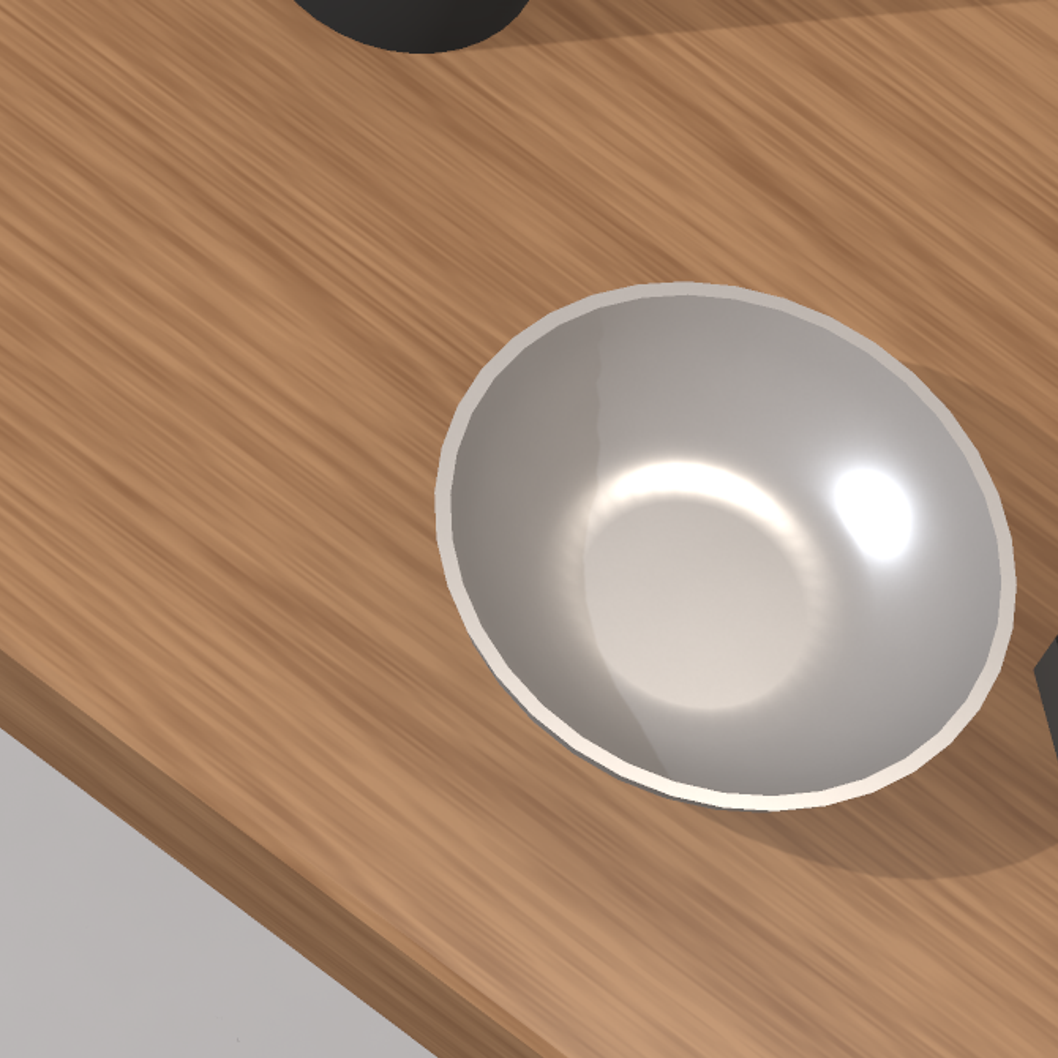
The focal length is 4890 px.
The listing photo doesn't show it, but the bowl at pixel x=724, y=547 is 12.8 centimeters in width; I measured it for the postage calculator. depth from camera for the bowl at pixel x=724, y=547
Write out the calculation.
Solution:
Real size = 12.8 cm (as stated)
Edges: (463, 397), (985, 699)
Size in the image = sqrt((985 - 463)^2 + (699 - 397)^2) = 603 px
Depth = focal length * real size / size in the image = 4890 * 12.8 / 603 = 103.8 cm
